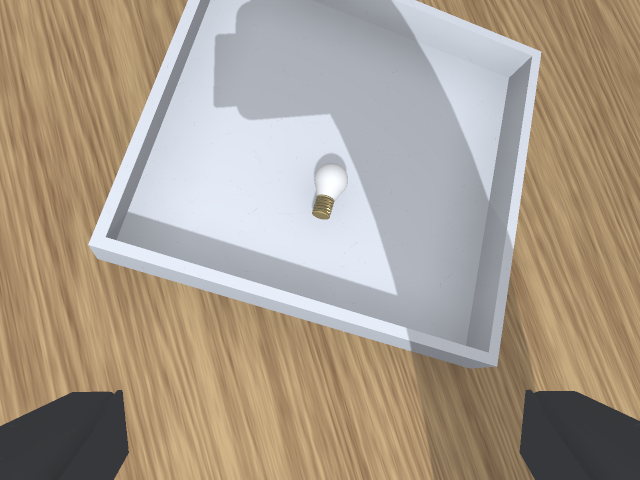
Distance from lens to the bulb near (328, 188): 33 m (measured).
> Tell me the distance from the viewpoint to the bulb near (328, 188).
That 33 m doesn't fit this picture. I'd estimate 33.4 centimetres.
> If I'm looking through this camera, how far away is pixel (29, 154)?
31.7 centimetres
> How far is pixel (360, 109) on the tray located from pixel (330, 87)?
2.6 centimetres
